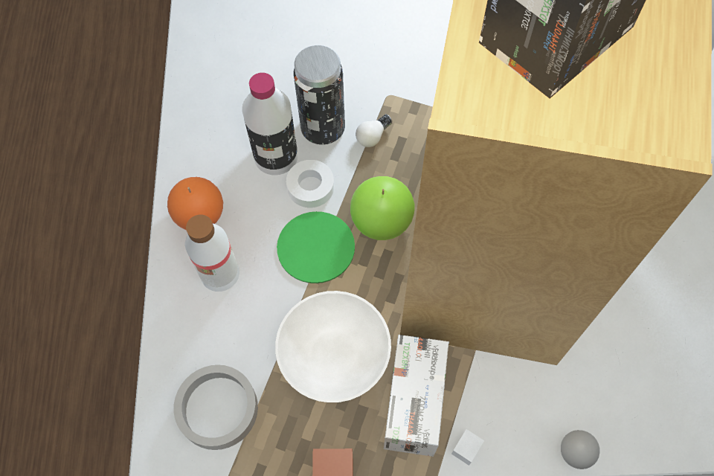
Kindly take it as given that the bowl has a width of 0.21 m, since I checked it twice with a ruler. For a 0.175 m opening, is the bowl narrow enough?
no

